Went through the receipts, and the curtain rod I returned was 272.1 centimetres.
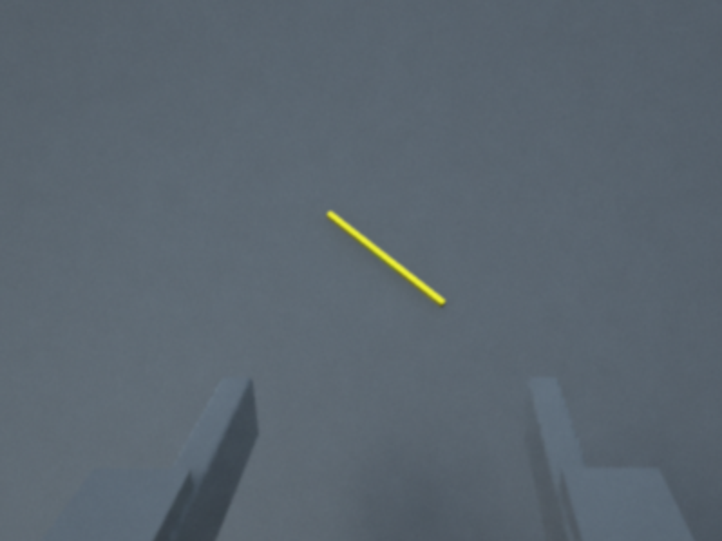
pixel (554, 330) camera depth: 23.8 centimetres.
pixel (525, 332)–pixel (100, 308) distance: 15.7 centimetres.
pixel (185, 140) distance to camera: 30.1 centimetres.
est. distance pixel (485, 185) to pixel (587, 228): 4.6 centimetres.
